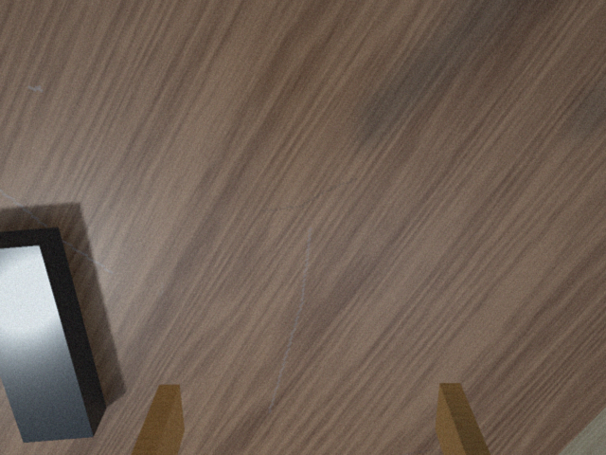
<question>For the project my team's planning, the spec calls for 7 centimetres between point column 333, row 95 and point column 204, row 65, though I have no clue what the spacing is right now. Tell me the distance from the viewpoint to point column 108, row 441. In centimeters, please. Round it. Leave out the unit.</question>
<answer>19</answer>
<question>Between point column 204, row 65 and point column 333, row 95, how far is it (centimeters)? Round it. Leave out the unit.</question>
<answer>3</answer>
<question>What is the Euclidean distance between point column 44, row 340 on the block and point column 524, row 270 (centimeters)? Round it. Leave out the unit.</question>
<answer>14</answer>
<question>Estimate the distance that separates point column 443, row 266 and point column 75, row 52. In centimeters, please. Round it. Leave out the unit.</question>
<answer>12</answer>
